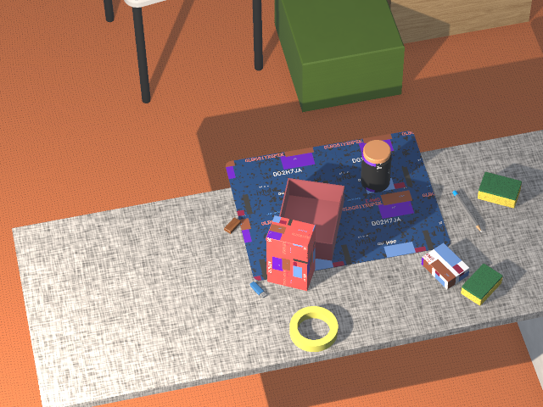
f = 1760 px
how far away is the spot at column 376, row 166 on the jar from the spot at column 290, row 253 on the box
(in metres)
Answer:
I'd say 0.35 m.
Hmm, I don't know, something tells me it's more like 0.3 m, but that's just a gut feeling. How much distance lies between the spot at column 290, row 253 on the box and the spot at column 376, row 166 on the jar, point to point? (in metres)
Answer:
Close to 0.35 m.
